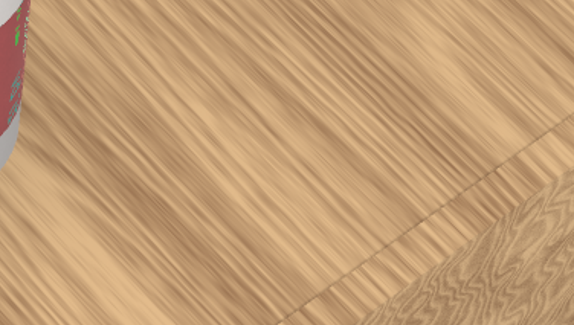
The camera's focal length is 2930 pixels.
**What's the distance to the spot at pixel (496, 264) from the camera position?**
690 millimetres

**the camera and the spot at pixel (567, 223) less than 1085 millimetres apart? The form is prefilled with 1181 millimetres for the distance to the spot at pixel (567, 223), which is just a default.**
yes

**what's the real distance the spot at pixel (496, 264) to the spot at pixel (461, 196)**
29 millimetres

